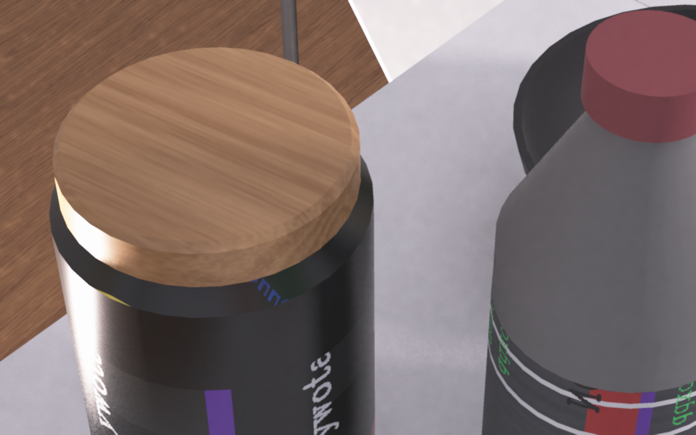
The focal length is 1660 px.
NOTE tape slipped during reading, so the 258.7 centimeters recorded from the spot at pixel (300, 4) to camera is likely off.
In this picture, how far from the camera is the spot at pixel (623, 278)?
37.5 centimeters.

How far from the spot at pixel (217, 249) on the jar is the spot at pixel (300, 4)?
257 centimeters.

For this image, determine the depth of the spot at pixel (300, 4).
292 centimeters.

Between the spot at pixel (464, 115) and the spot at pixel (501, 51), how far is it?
4.2 centimeters.

